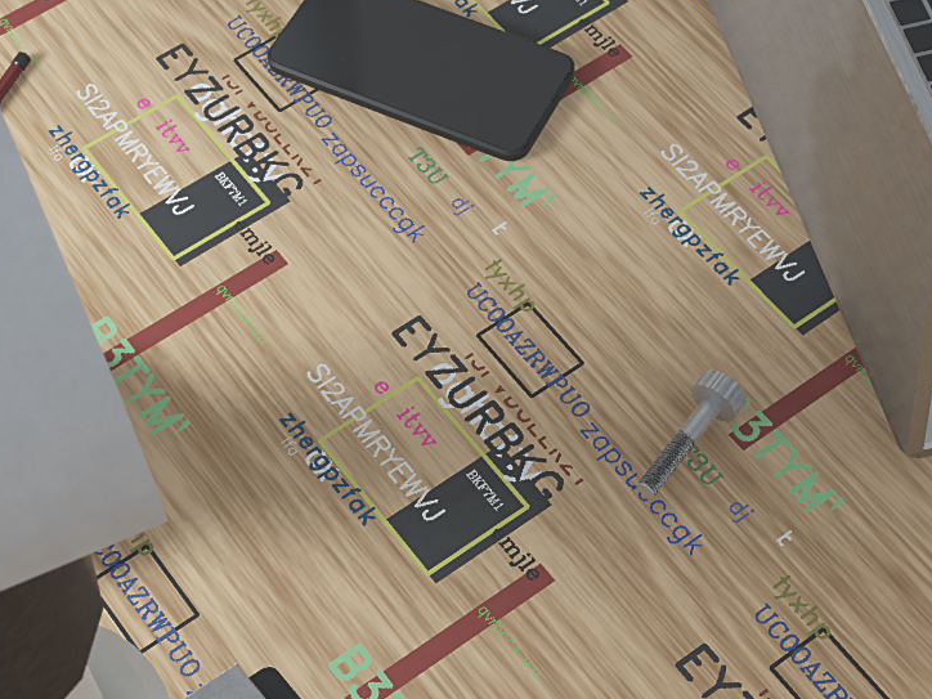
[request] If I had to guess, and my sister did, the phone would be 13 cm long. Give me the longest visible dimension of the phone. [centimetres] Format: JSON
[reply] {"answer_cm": 14.8}
